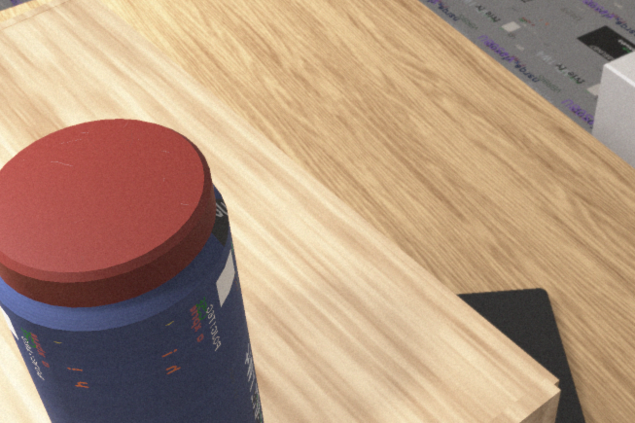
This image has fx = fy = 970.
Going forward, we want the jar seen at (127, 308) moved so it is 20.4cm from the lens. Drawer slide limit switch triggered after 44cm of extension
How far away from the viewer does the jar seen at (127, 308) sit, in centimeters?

Looks like 28.4cm.

